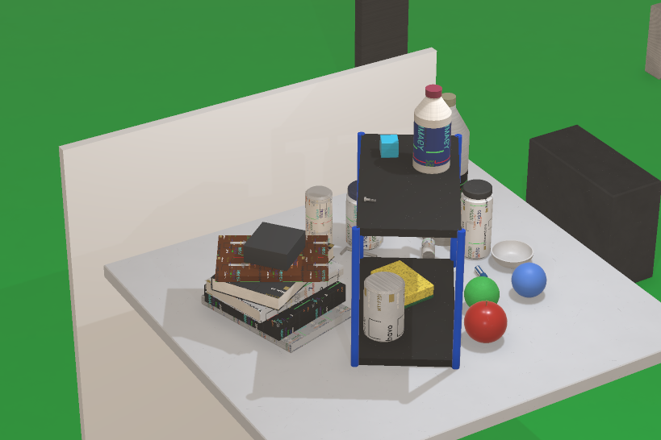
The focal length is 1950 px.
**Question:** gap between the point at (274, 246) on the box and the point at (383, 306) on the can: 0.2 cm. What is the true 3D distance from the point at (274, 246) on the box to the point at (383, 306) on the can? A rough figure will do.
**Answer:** About 0.2m, going by the photo. Is 0.2 cm a typo?

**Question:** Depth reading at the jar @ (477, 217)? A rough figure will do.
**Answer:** Around 3.8m

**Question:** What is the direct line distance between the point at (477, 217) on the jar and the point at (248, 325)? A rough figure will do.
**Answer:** Around 0.5m

